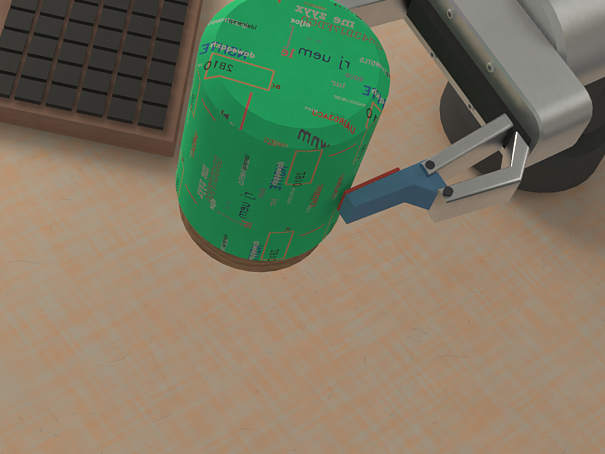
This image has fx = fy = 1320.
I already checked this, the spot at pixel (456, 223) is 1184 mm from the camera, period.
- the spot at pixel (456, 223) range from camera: 1184 mm.
